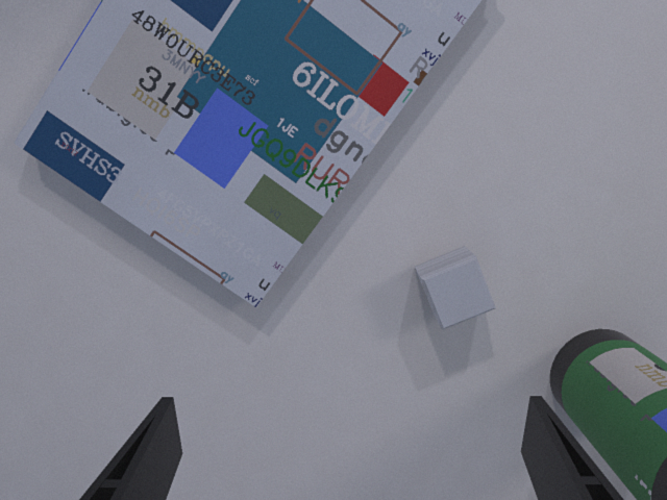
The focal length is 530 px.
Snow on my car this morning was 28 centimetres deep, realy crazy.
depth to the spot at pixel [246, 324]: 26 centimetres
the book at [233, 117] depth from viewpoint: 22 centimetres
